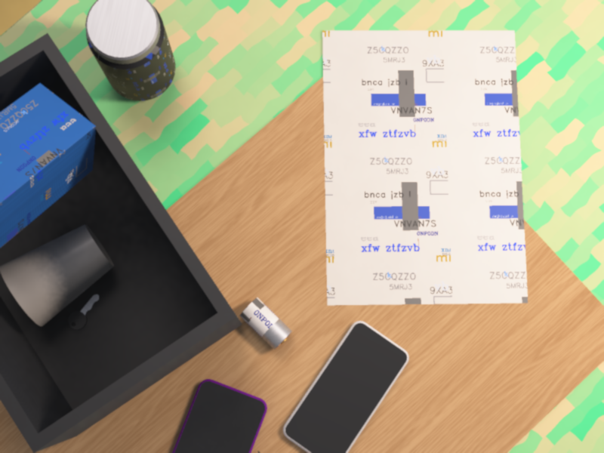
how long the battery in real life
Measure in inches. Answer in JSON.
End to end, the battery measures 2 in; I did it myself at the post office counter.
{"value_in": 2}
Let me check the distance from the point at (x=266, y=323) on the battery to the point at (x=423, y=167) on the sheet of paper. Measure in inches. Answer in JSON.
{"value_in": 9.3}
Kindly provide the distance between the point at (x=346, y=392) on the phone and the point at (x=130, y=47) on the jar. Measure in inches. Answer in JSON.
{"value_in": 15.8}
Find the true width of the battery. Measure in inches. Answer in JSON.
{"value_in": 1}
